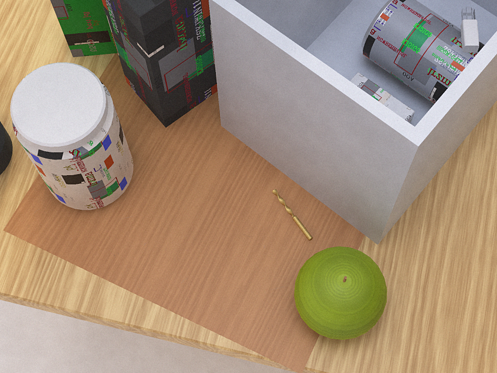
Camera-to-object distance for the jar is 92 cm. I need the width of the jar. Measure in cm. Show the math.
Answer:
Depth ≈ 92.0 cm (from the question)
Endpoints: (32, 161), (115, 109)
Size in pixels = √((115 − 32)² + (161 − 109)²) = 98 px
Focal length ≈ 810 px
Actual size = depth × size in pixels ÷ focal length = 92.0 × 98 ÷ 810 = 11.1 cm
